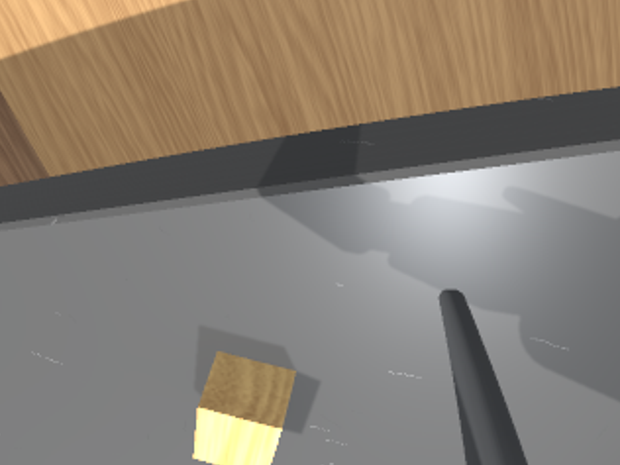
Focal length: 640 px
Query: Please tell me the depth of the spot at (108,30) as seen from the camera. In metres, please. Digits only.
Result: 0.922
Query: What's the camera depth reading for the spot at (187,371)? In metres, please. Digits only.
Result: 0.247
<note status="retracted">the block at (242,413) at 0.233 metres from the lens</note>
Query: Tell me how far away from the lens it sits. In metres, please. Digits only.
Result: 0.217
